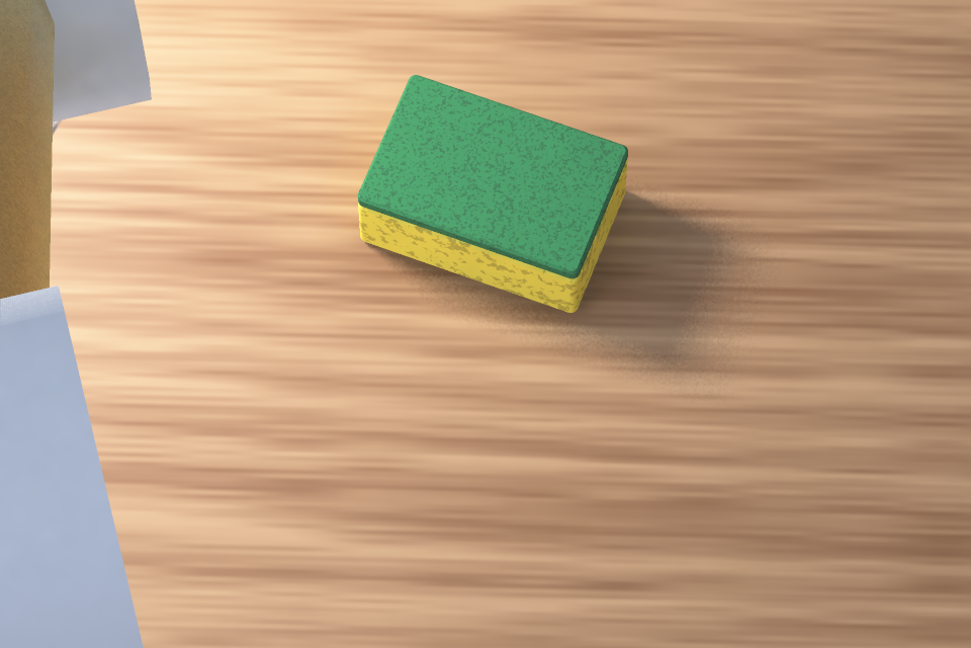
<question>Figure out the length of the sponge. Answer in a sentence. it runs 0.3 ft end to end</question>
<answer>The longest visible dimension of the sponge is 0.3 ft.</answer>
